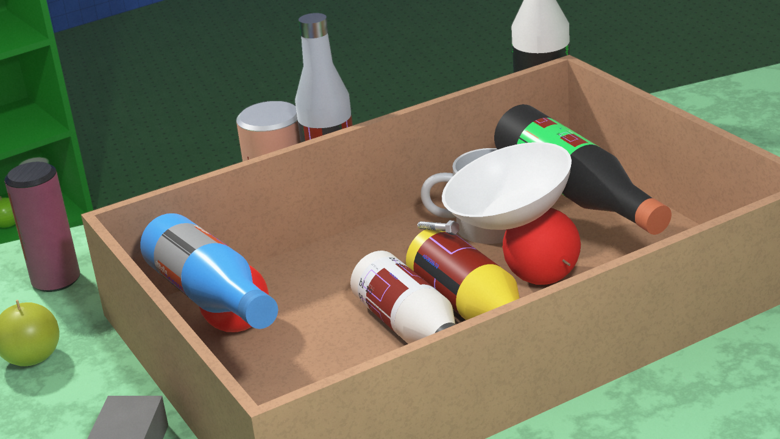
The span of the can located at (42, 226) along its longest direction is 0.14 m.
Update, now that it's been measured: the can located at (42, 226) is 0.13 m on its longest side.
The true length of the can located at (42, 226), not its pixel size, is 0.13 m.
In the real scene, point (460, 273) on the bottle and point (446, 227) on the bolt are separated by 0.05 m, point to point.
